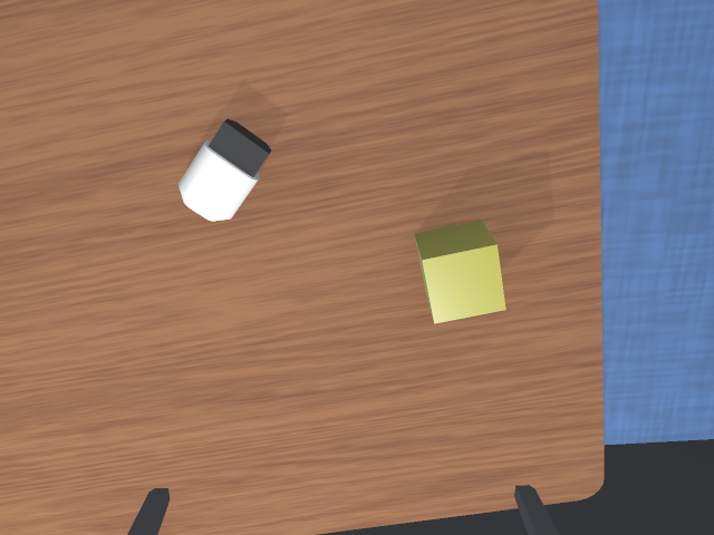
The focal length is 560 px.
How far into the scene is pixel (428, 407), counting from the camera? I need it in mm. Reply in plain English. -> The camera sees pixel (428, 407) at a depth of 323 mm.
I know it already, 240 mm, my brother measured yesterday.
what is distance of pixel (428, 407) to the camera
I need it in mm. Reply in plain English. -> The depth of pixel (428, 407) is 240 mm.
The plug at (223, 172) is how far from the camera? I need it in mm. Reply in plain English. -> The depth of the plug at (223, 172) is 185 mm.
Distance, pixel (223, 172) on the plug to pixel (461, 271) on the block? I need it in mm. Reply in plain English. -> As the crow flies, pixel (223, 172) on the plug to pixel (461, 271) on the block is 86 mm.
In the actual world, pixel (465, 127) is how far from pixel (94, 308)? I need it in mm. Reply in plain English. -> Measured point to point, pixel (465, 127) and pixel (94, 308) are 157 mm apart.
